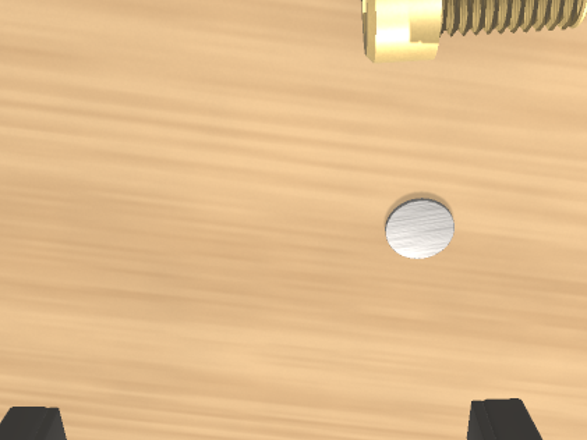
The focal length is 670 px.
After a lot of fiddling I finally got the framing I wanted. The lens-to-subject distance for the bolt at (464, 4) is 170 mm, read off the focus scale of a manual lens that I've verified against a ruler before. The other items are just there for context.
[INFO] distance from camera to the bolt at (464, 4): 170 mm
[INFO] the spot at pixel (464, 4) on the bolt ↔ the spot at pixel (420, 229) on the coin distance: 82 mm
